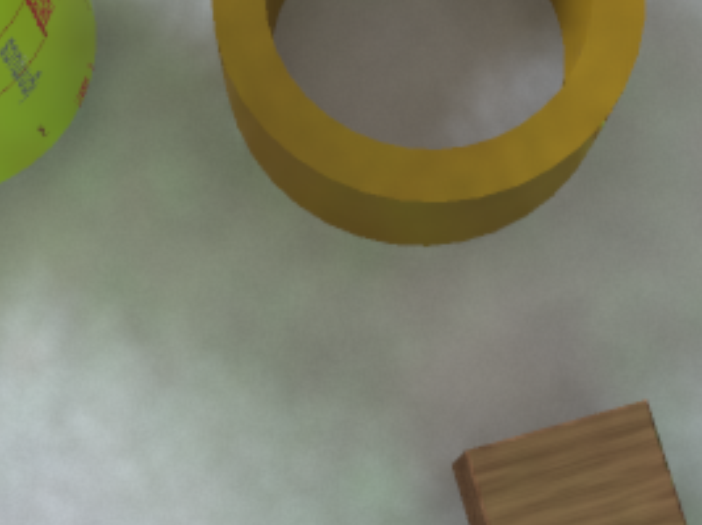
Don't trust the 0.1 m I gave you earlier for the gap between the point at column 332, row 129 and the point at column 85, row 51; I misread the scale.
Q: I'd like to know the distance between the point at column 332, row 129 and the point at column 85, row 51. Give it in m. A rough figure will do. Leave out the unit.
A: 0.07
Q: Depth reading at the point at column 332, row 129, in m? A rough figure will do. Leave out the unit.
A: 0.38
